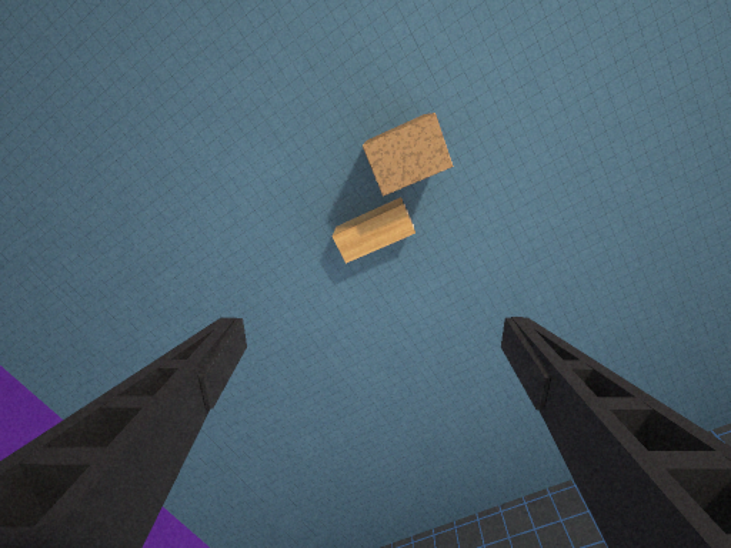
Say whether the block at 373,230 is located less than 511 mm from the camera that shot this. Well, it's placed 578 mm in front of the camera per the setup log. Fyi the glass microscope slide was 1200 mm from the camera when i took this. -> no
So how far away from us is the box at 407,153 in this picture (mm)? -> 464
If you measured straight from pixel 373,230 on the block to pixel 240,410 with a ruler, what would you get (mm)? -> 510
